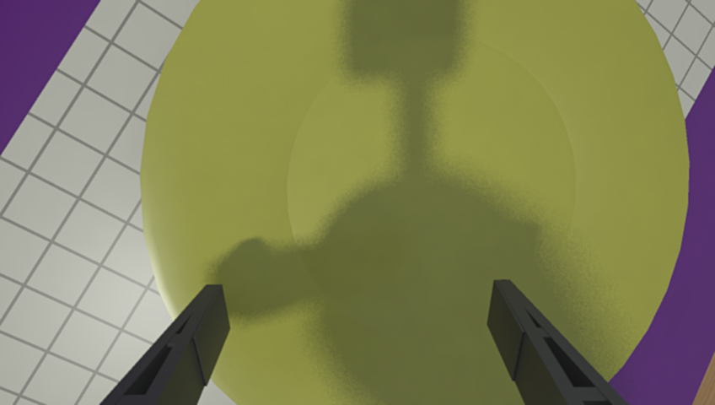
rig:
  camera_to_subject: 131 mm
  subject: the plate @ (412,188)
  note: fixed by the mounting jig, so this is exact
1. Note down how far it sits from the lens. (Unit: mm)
131 mm
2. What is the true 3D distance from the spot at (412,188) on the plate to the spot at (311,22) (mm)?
61 mm
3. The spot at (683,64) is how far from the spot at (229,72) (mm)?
173 mm
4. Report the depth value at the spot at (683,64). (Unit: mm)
154 mm
